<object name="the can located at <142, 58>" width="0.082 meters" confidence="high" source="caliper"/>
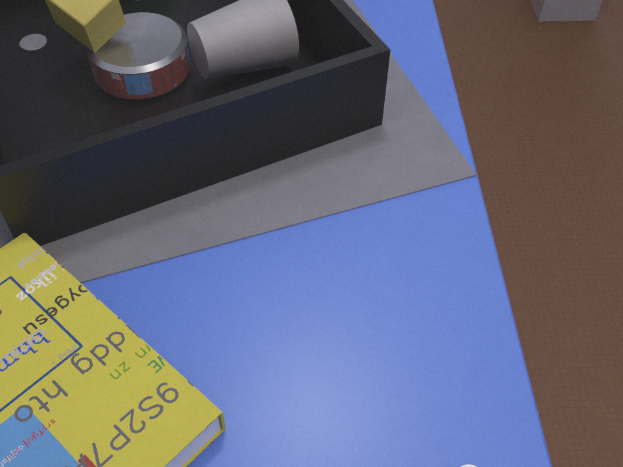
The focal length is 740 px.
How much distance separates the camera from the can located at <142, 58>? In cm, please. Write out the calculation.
Actual size ≈ 8.2 cm (given)
Endpoints: (90, 63), (187, 49)
Apparent size = sqrt((187 - 90)^2 + (63 - 49)^2) = 98 px
Distance = focal length * actual size / apparent size = 740 * 8.2 / 98 = 61.9 cm
